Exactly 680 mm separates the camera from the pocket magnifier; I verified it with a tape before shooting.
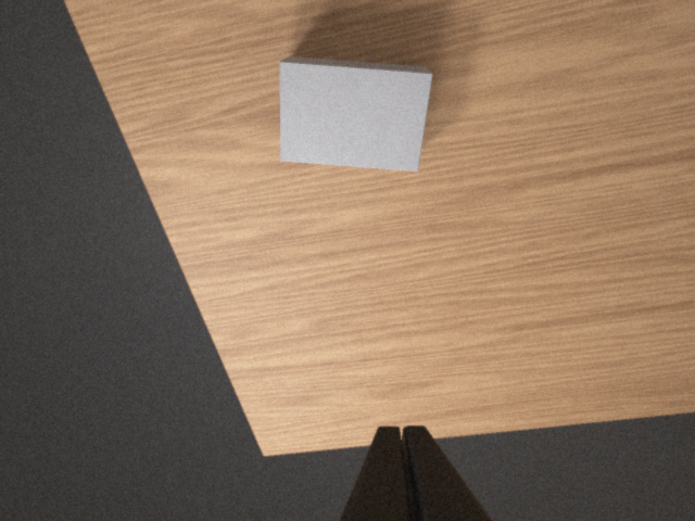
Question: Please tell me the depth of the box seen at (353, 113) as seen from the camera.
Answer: roughly 343 mm

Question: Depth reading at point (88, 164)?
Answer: roughly 1403 mm

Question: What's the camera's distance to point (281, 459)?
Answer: roughly 2077 mm

